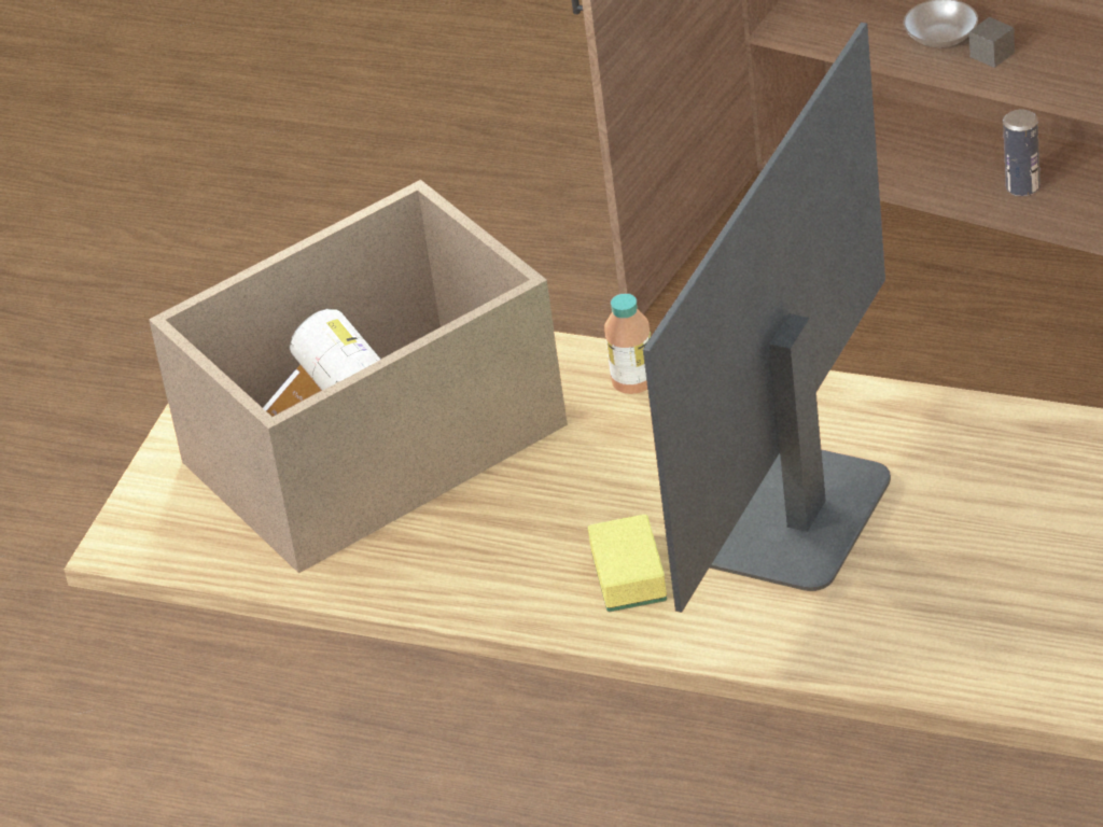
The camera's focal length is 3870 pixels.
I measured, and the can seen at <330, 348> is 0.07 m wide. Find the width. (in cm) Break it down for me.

True size = 7.0 cm (given)
No estimate is needed, so the answer is 7.0 cm.
